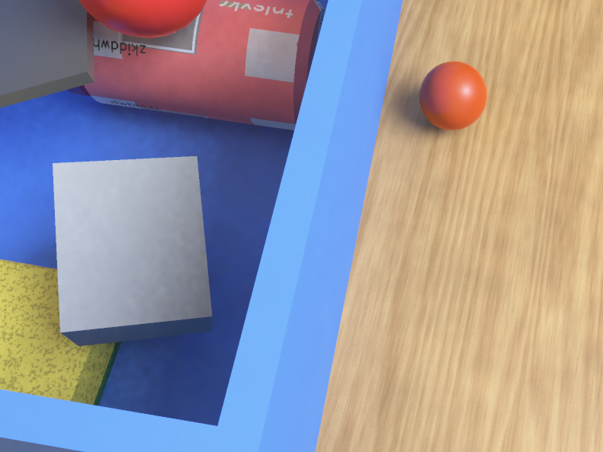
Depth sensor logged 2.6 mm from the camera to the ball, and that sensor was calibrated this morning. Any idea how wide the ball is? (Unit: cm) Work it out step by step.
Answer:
2.6 mm can't be right, so I'll go by the picture.
Depth ≈ 43.0 cm
Edge pixels: (419, 95), (486, 95)
Size in the image = 486 - 419 = 67 px
Focal length ≈ 700 px
Physical size = depth · size in the image / focal length = 43.0 · 67 / 700 = 4.1 cm
